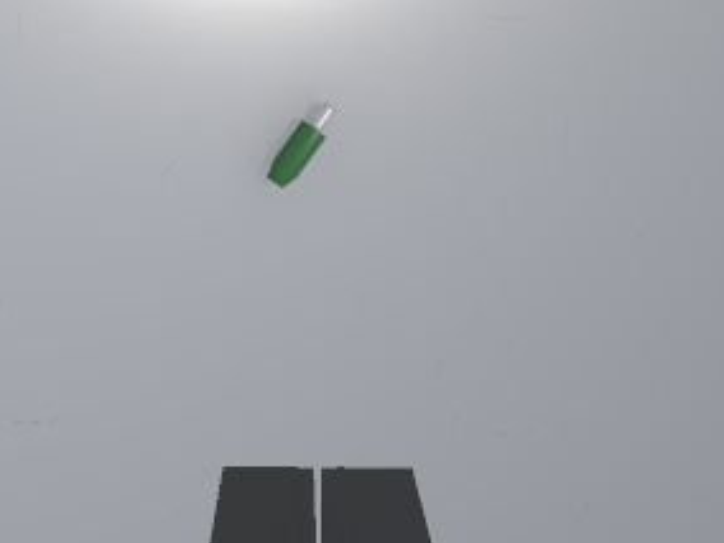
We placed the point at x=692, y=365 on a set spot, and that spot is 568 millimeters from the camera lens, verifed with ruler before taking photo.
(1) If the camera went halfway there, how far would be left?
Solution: Going by the figure you gave, it's 284 millimeters.
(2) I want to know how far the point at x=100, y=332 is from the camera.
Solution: 397 millimeters from the camera.
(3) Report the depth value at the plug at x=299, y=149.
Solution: It's 386 millimeters away.
